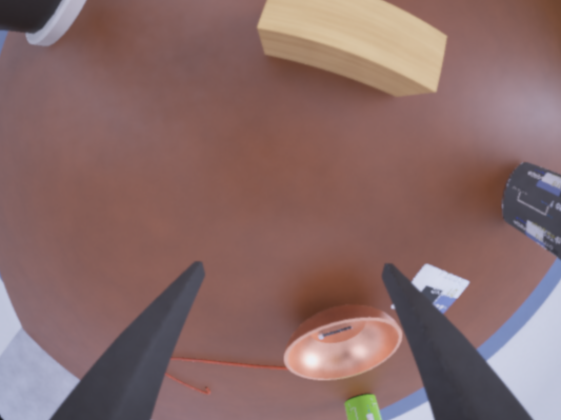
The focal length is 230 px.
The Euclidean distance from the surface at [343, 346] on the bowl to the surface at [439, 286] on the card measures 0.112 metres.
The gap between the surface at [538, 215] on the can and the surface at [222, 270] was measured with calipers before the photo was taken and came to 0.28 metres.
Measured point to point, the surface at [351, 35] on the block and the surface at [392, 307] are 0.232 metres apart.
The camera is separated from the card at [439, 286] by 0.19 metres.
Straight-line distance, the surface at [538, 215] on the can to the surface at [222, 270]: 0.28 metres.
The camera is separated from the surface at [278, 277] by 0.181 metres.
